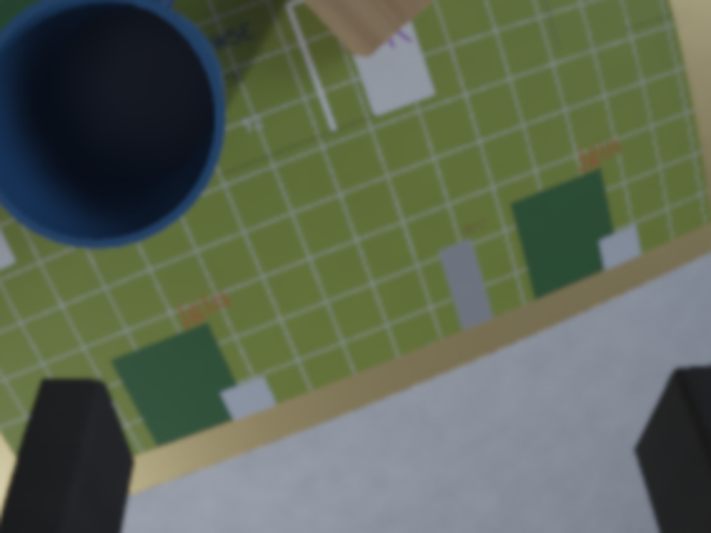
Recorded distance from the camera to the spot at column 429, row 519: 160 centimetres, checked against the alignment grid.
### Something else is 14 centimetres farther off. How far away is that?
174 centimetres

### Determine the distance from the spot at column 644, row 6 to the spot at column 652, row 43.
2.3 centimetres

